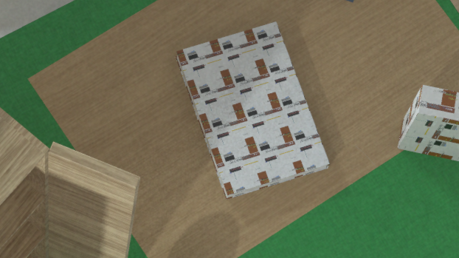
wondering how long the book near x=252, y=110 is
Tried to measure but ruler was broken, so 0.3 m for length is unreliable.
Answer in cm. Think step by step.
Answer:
Distance ≈ 284.1 cm
Edges: (226, 36), (278, 183)
Apparent span = √((278 - 226)² + (183 - 36)²) = 156 px
Focal length ≈ 1950 px
Real span = distance · apparent span / focal length = 284.1 · 156 / 1950 = 22.7 cm
